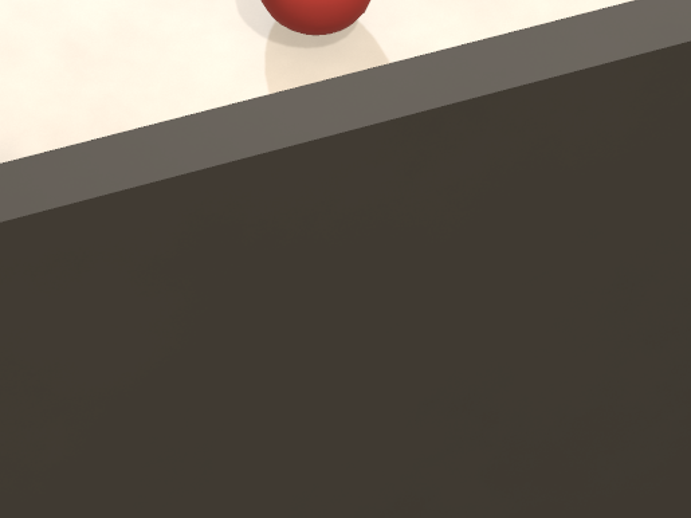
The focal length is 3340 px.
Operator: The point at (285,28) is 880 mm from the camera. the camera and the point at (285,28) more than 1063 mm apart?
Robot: no
